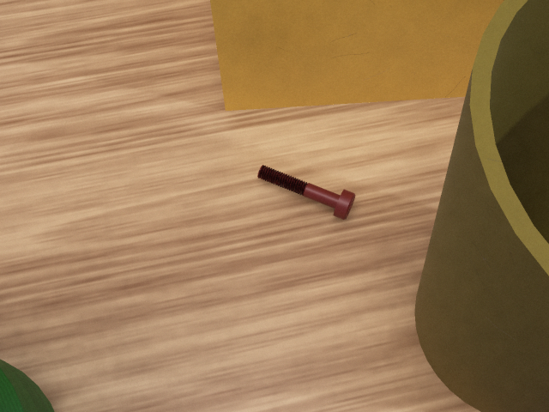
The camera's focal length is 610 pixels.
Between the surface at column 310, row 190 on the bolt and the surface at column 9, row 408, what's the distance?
0.107 m
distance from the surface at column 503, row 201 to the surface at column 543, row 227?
0.112 m
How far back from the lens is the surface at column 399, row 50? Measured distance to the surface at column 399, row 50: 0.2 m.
0.2 m
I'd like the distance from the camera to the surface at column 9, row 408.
0.146 m
